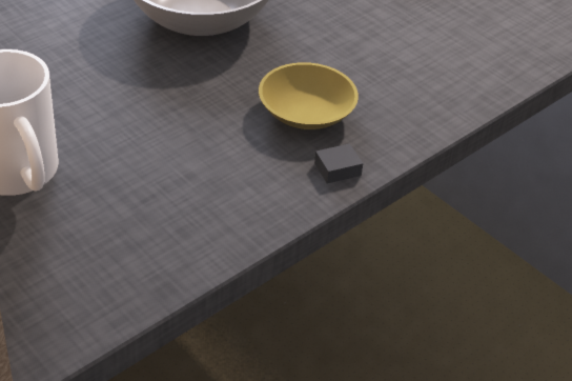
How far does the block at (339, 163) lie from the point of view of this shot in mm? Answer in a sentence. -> The distance between the lens and the block at (339, 163) is 849 millimeters.
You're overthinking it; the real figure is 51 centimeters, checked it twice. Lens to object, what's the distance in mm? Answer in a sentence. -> Along the camera's viewing axis, the block at (339, 163) is 510 millimeters out.
